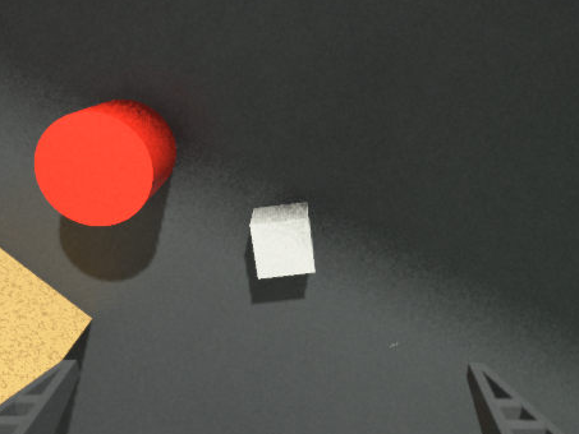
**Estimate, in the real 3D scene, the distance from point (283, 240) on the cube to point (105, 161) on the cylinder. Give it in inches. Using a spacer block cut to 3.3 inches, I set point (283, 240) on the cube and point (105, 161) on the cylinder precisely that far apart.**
3.3 inches

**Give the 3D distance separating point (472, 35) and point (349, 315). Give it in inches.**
5.9 inches

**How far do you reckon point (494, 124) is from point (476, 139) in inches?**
0.4 inches

